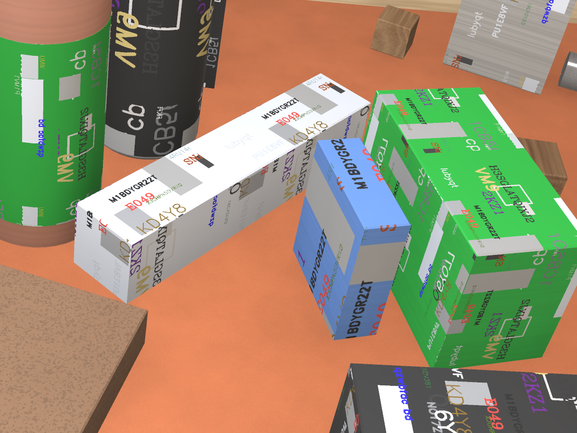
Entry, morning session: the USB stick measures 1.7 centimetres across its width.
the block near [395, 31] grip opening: 3 centimetres.
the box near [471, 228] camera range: 47 centimetres.
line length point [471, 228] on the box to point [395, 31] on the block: 29 centimetres.
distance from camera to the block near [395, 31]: 73 centimetres.
